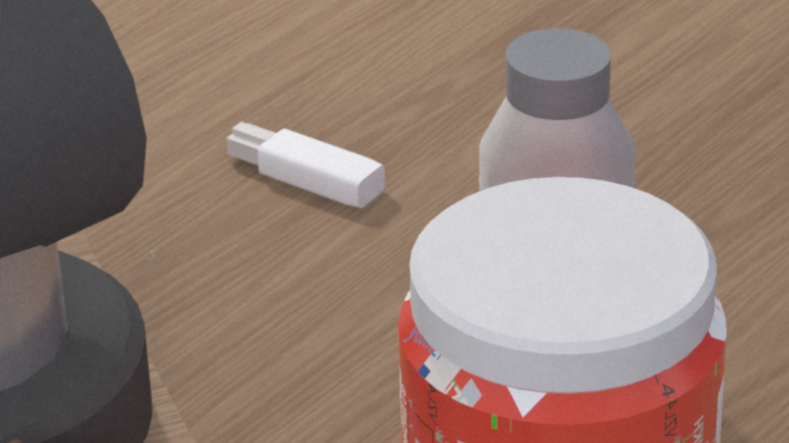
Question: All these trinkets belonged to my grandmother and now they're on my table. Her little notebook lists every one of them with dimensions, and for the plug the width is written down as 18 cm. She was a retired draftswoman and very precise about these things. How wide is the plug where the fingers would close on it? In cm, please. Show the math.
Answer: 18 cm can't be right, so I'll go by the picture.
Depth ≈ 82.9 cm
Endpoints: (296, 186), (314, 139)
Apparent size = √((314 - 296)² + (186 - 139)²) = 50 px
Focal length ≈ 2450 px
Actual size = depth · apparent size / focal length = 82.9 · 50 / 2450 = 1.7 cm
